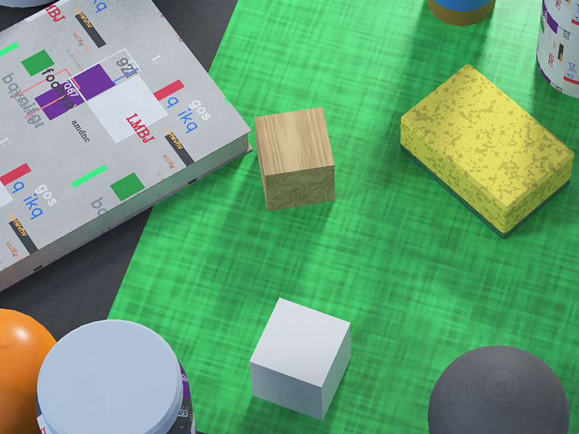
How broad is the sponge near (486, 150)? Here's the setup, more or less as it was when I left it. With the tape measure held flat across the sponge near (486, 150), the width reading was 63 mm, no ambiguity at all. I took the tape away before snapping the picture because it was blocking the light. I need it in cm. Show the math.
Actual size ~ 6.3 cm (as stated)
There's nothing to calculate: the width is 6.3 cm.
